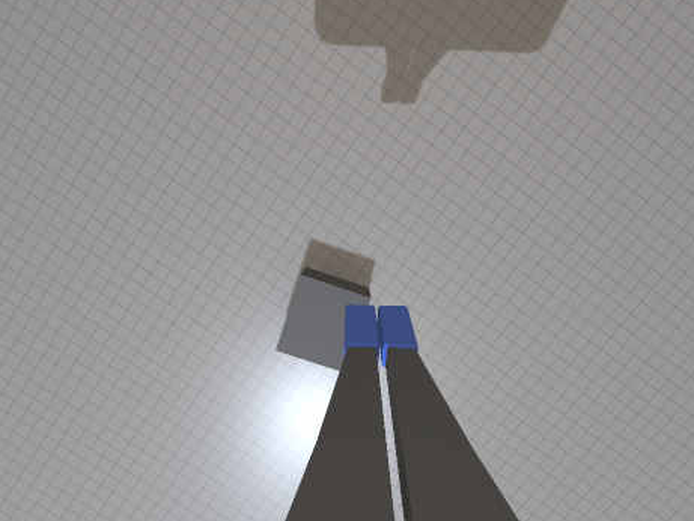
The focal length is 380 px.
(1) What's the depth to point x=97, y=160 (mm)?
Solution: That's 244 mm.
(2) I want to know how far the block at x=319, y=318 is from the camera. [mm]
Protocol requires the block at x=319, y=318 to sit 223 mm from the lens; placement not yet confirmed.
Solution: It's roughly 228 mm from the lens.
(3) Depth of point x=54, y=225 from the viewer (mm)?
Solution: Somewhere near 250 mm.
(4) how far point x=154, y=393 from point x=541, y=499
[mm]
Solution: ~283 mm
